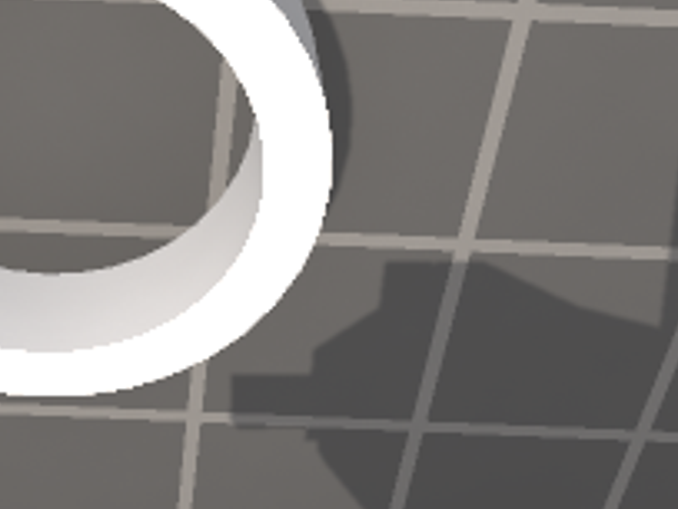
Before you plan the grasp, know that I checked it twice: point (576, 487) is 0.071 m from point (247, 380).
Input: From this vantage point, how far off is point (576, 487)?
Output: 0.267 m
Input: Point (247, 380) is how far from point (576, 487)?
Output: 0.071 m
